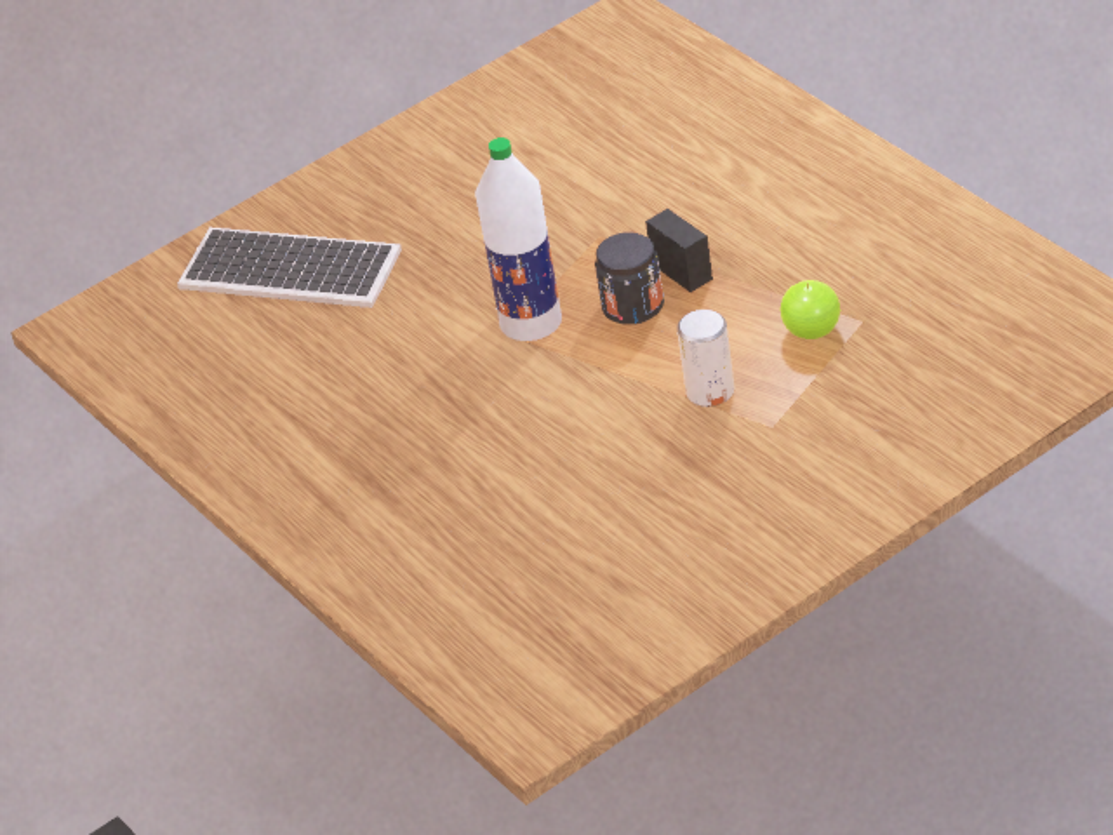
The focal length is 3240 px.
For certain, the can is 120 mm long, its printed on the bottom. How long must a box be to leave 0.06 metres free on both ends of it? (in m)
0.24 metres.
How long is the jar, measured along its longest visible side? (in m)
Around 0.11 metres.
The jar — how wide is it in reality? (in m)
Around 0.07 metres.
